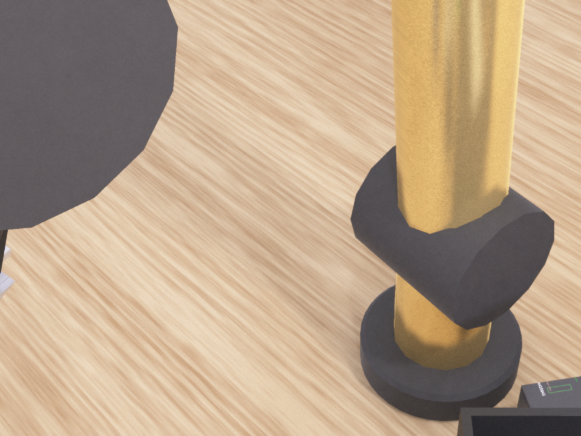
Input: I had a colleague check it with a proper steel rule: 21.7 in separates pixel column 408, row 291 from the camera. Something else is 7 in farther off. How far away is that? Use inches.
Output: That would be 28.7 in.
